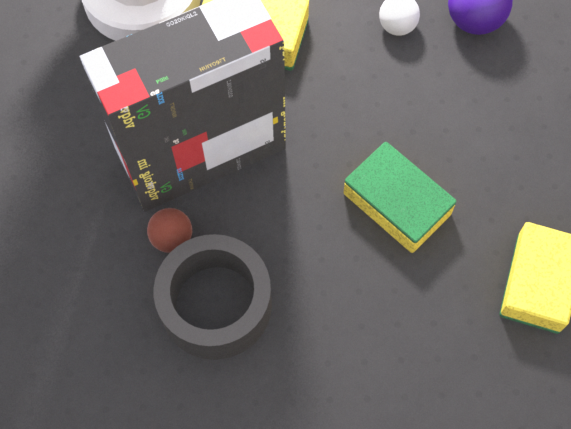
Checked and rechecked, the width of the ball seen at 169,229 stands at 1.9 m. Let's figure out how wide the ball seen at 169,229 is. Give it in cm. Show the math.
1.9 m can't be right, so I'll go by the picture.
Depth ≈ 85.3 cm
Endpoints: (150, 241), (187, 216)
Size in pixels = √((187 − 150)² + (241 − 216)²) = 45 px
Focal length ≈ 900 px
True size = depth × size in pixels / focal length = 85.3 × 45 / 900 = 4.3 cm
